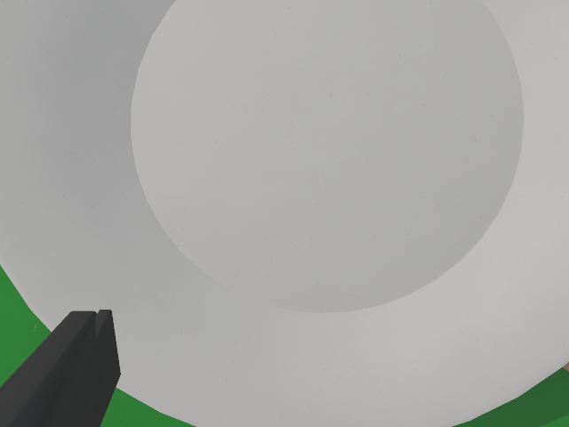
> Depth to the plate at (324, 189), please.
about 21.9 cm
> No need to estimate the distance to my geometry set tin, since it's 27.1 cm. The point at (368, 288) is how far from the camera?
about 23.3 cm
